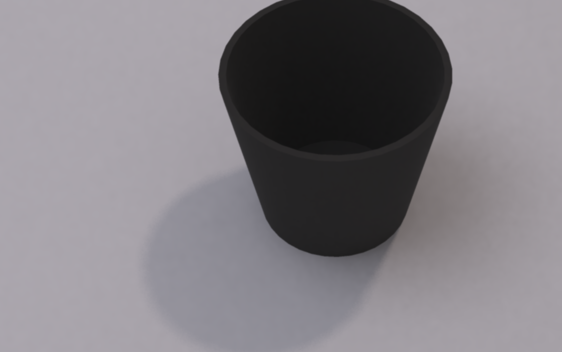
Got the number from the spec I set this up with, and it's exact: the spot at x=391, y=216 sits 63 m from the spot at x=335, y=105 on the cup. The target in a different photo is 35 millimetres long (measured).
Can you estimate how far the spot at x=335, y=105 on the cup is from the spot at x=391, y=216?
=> 63 m can't be right. It looks like about 63 millimetres.
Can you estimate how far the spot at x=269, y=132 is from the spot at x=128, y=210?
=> 69 millimetres
